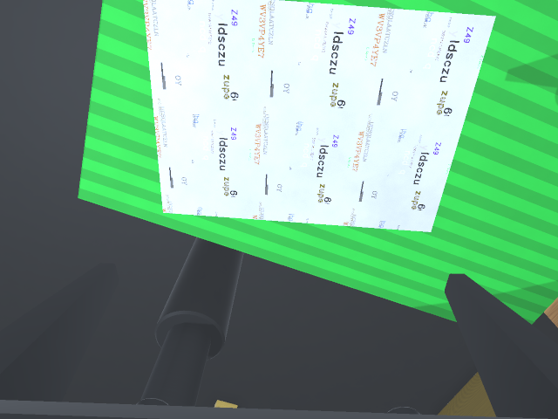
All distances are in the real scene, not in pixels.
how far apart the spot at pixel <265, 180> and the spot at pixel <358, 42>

Close to 15.5 cm.

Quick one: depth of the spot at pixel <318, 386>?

157.9 cm, roughly.

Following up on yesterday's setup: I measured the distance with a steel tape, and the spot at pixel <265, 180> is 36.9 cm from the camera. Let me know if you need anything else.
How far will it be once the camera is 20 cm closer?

That would be 16.9 cm.

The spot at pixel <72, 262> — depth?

131 cm from the camera.

